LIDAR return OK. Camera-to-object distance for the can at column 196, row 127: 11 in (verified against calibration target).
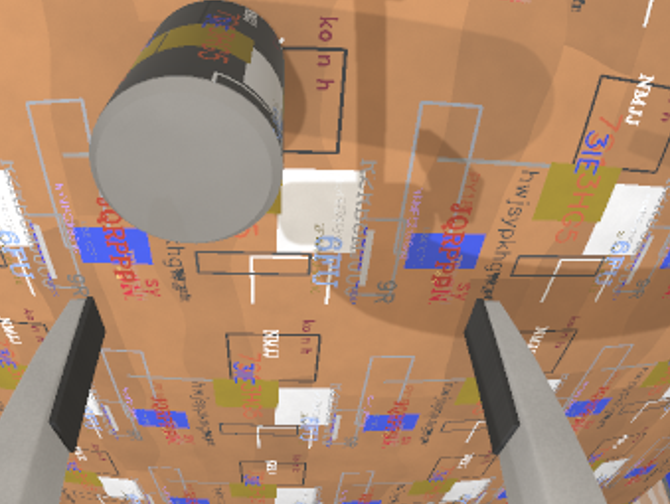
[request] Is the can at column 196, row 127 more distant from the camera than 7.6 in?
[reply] Yes.
